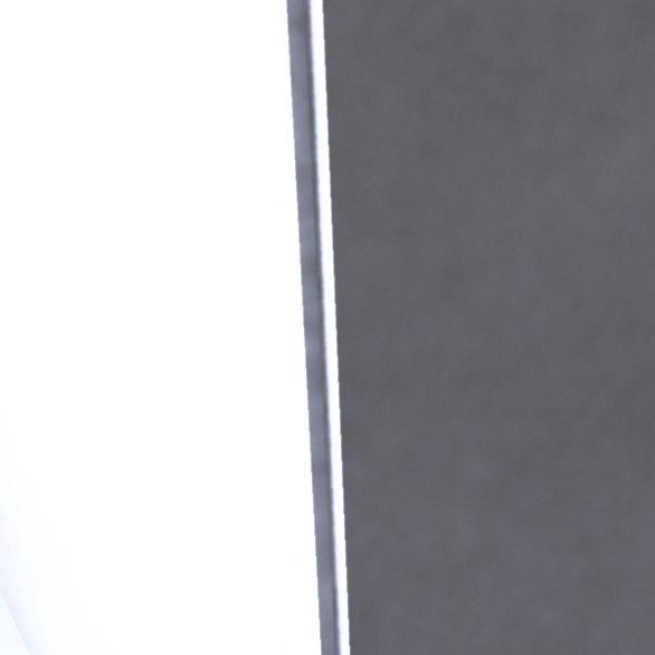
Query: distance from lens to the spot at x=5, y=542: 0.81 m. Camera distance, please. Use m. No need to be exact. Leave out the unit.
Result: 0.81
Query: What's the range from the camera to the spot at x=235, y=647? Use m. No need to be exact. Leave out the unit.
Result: 0.45
